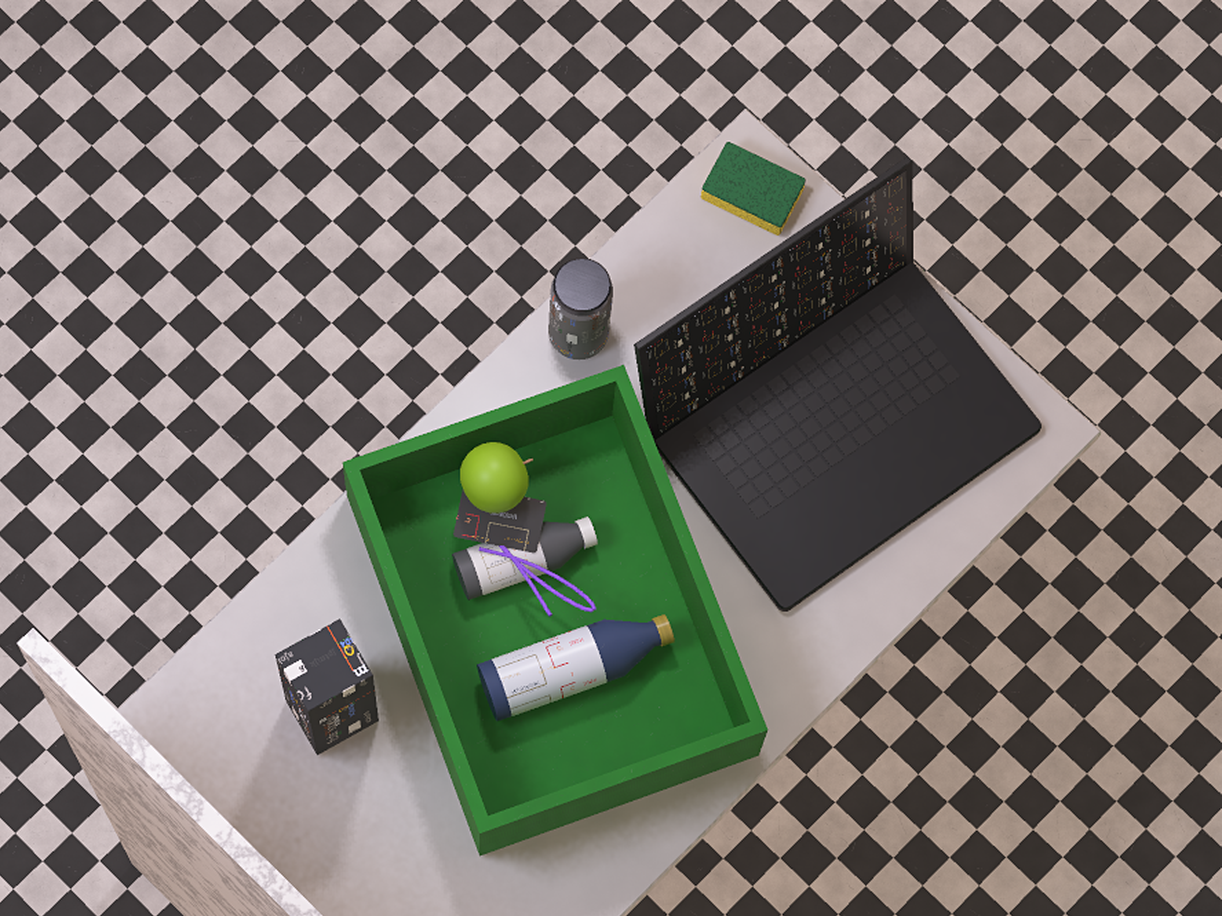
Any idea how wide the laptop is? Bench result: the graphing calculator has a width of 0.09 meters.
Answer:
about 0.34 meters
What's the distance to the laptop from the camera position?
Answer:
about 3.69 meters
